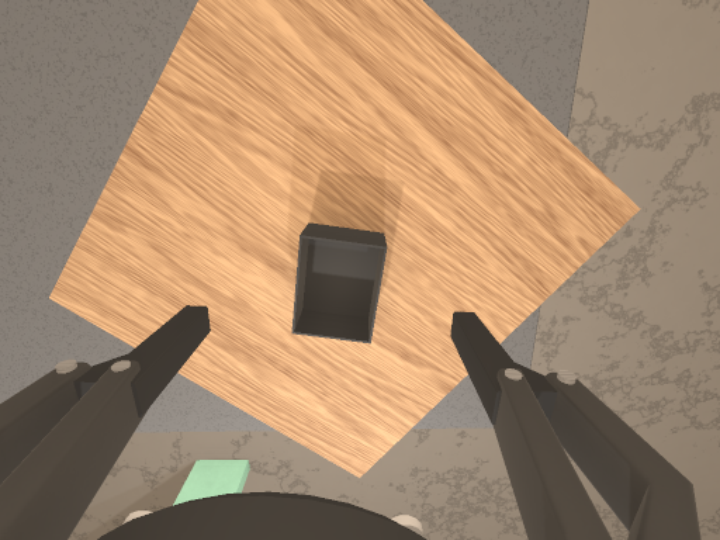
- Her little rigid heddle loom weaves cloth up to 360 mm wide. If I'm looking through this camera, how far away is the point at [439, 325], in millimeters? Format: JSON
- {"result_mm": 372}
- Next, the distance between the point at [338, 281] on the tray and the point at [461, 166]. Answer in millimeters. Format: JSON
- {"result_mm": 160}
